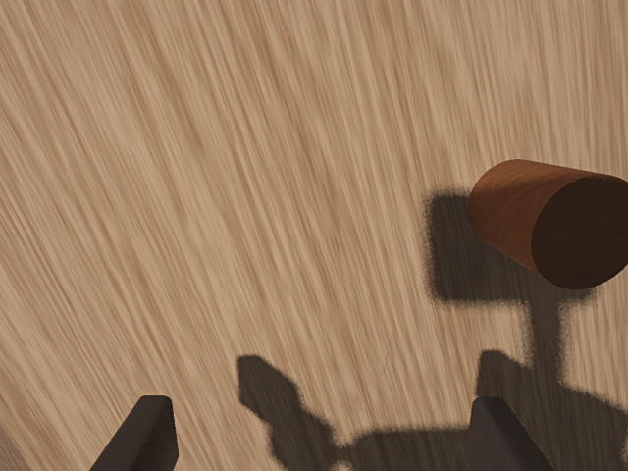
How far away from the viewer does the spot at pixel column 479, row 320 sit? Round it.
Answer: 15 centimeters
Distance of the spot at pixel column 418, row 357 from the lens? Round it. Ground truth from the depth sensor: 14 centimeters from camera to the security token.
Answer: 16 centimeters
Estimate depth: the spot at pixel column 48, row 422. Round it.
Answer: 15 centimeters
